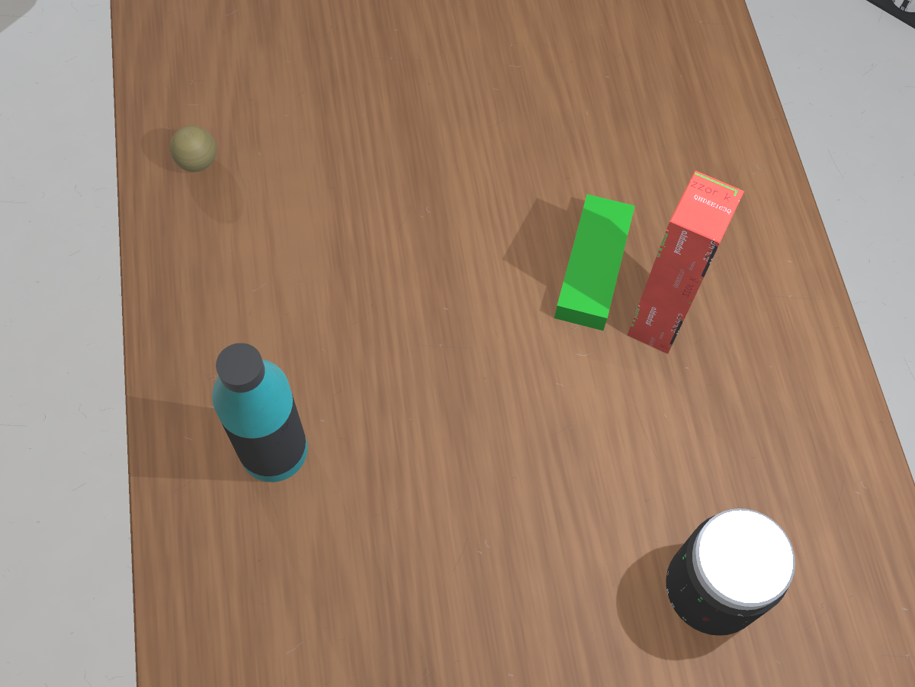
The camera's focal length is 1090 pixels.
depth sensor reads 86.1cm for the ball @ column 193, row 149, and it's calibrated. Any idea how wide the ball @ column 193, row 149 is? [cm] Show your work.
Depth: about 86.1 cm (your figure)
Edges: (170, 148), (216, 148)
Span in the image = 216 - 170 = 46 px
Physical span = depth * span in the image / focal length = 86.1 * 46 / 1090 = 3.6 cm
